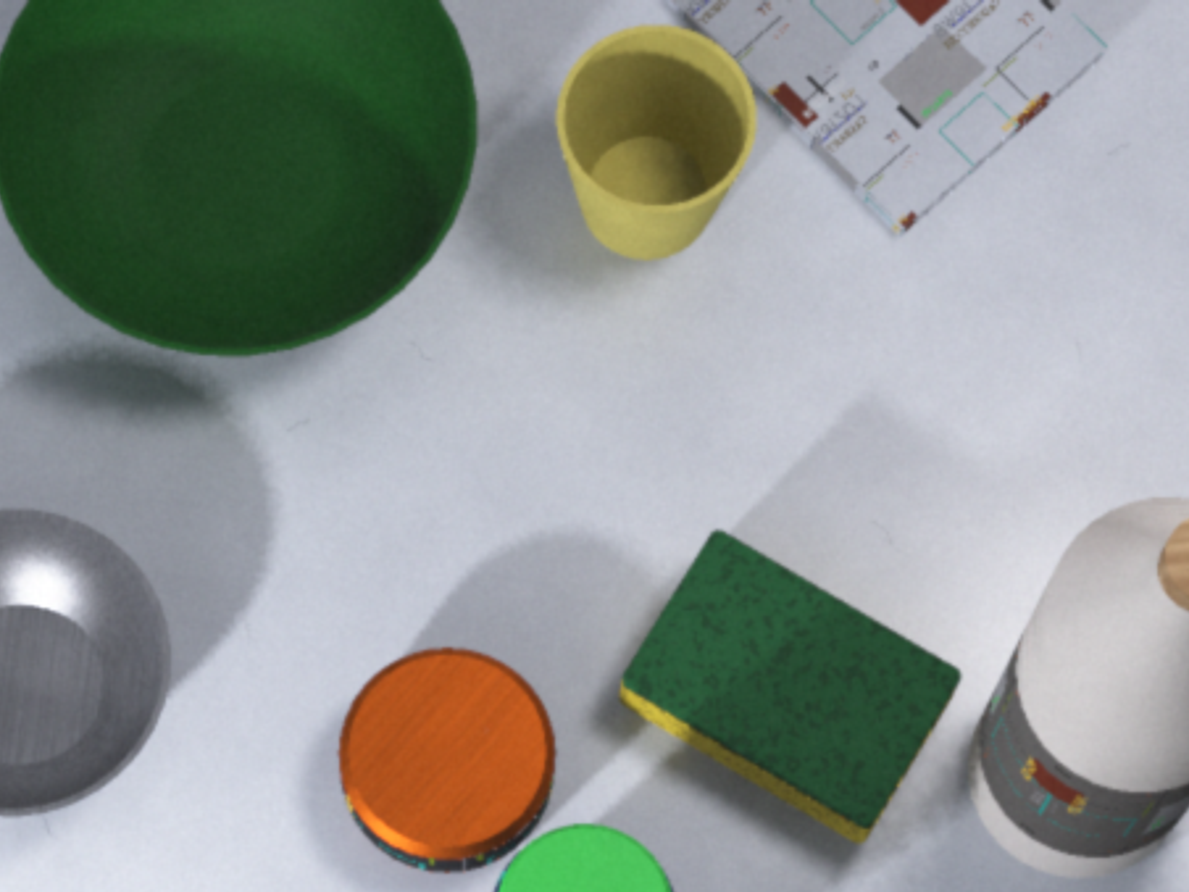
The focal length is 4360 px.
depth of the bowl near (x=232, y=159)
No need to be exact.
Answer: Roughly 1.8 meters.
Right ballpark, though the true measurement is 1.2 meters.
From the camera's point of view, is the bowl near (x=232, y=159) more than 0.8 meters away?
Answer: Yep.
